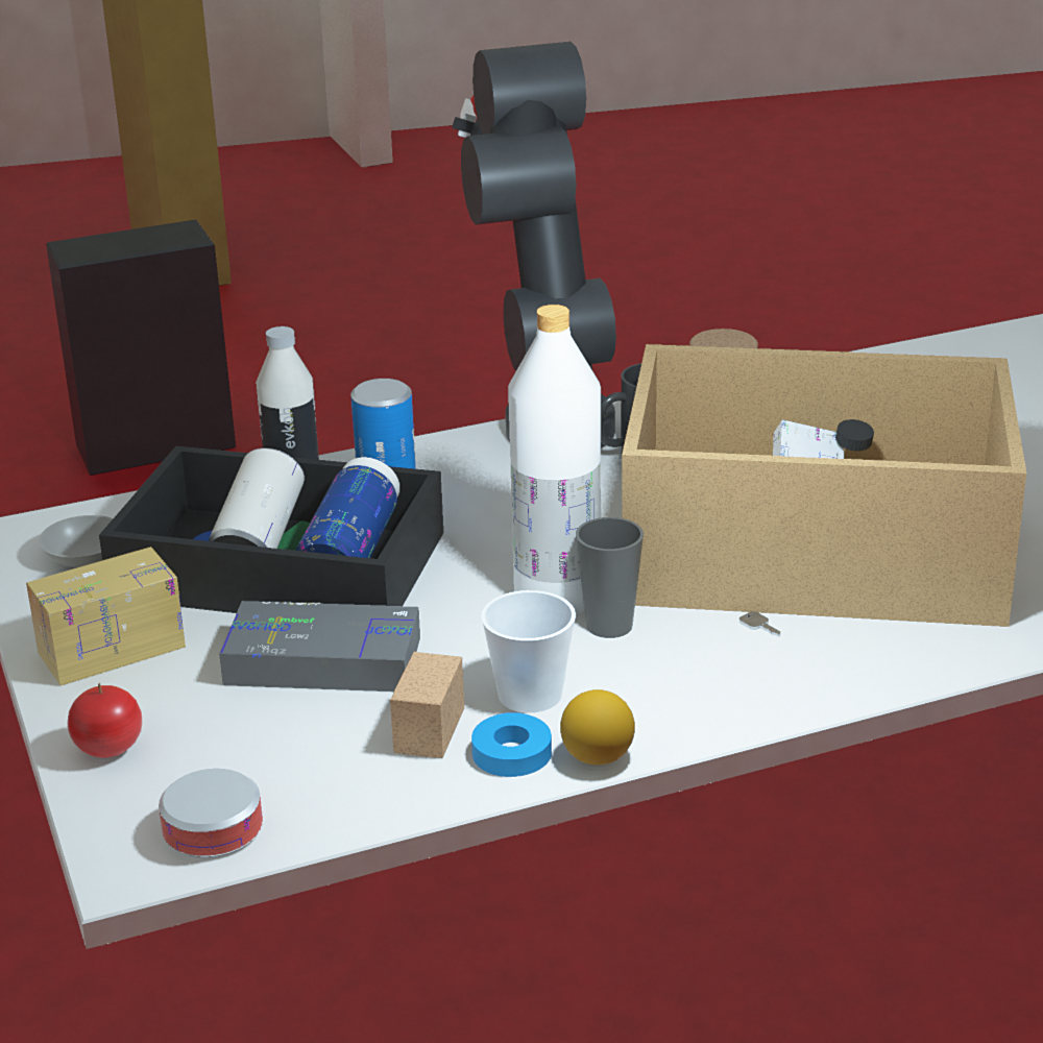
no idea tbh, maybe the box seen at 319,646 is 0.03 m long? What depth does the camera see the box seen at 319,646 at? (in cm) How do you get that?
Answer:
Actual size ≈ 18.2 cm
Opposite edges: (225, 643), (416, 649)
Size in the image = √((416 − 225)² + (649 − 643)²) = 191 px
Focal length ≈ 1960 px
Distance from the camera = focal length × actual size ÷ size in the image = 1960 × 18.2 ÷ 191 = 186.8 cm
